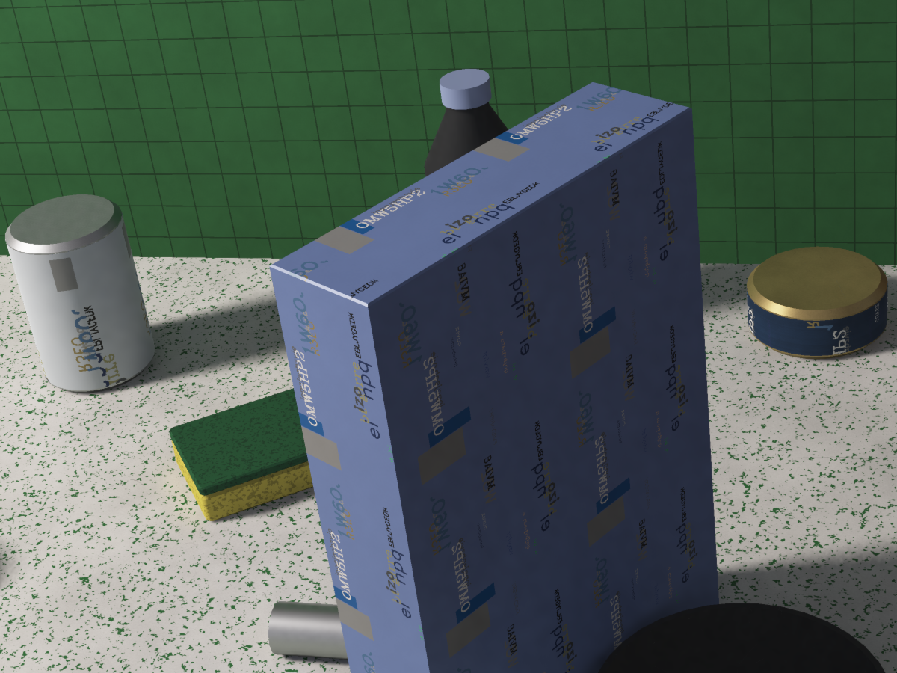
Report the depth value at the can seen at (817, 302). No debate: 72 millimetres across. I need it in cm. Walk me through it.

True span = 7.2 cm, as given
Opposite edges: (747, 302), (886, 302)
Apparent span = 886 - 747 = 139 px
Focal length ~ 1780 px
Depth = focal length * true span / apparent span = 1780 * 7.2 / 139 = 92.2 cm
